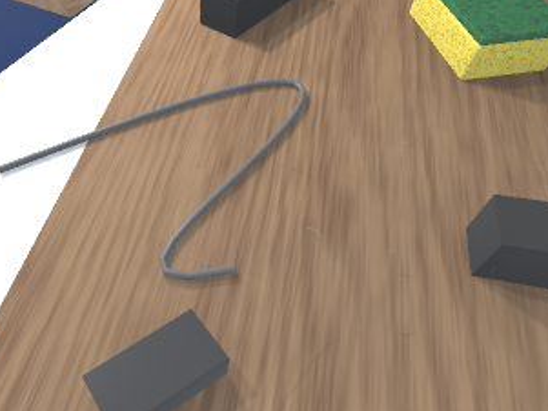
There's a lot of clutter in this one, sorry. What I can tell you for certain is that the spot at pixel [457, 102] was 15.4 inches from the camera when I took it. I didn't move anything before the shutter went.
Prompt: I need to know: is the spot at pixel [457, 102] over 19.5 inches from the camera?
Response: no

